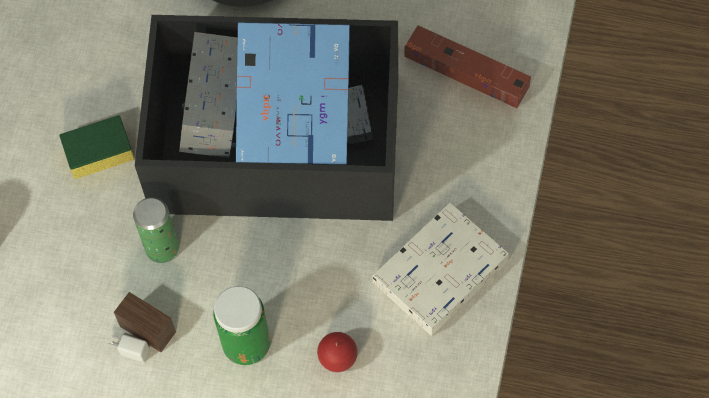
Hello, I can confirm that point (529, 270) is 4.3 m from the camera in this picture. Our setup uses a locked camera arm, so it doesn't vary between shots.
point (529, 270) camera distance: 4.3 m
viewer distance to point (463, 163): 3.53 m
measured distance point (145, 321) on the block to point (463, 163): 0.76 m
